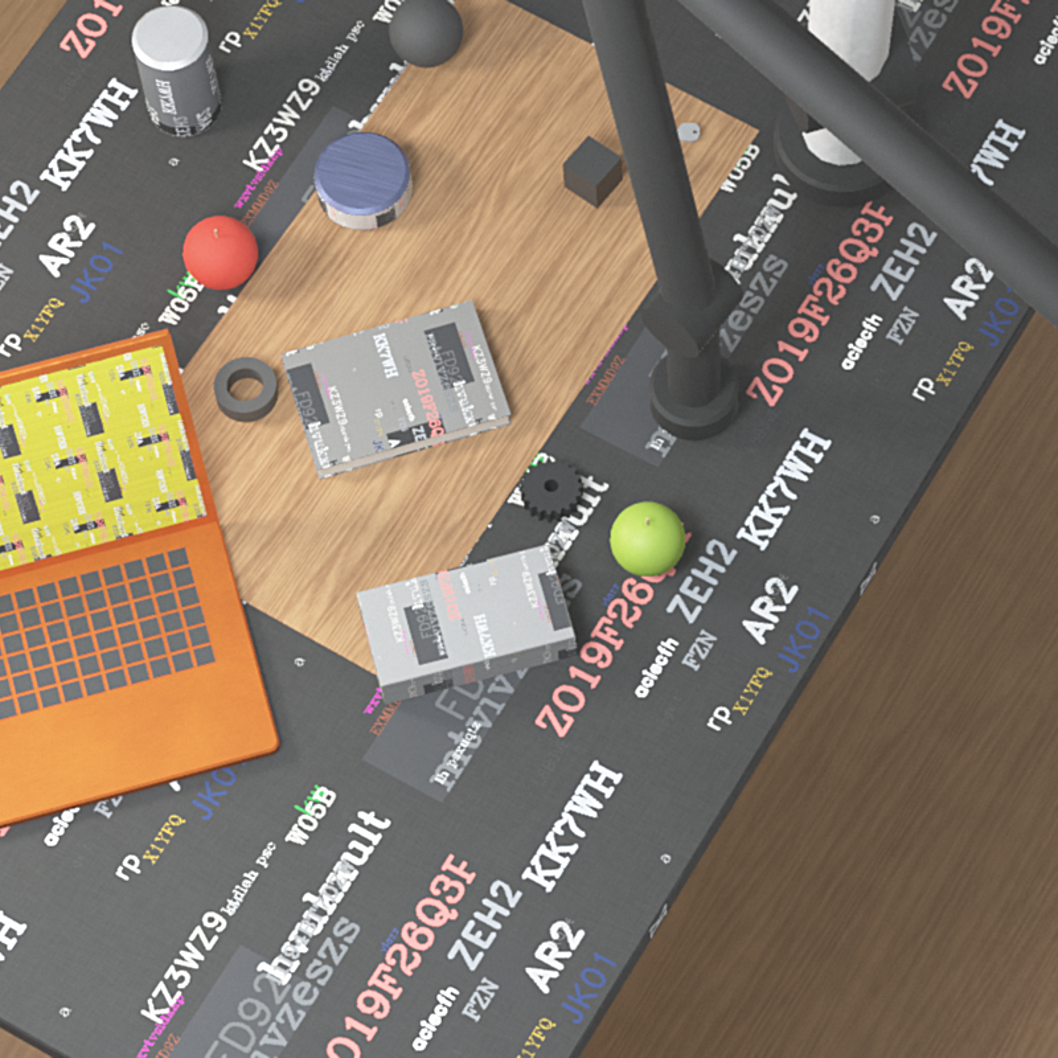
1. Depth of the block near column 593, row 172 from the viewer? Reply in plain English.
Roughly 12.3 feet from the viewpoint.
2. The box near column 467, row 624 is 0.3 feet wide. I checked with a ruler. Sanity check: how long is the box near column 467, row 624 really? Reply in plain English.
It's 0.5 feet long.
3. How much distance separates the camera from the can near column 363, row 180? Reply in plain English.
11.6 feet from the camera.
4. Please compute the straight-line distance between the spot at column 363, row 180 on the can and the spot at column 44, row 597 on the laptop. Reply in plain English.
1.5 feet
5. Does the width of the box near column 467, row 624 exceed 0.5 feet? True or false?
False
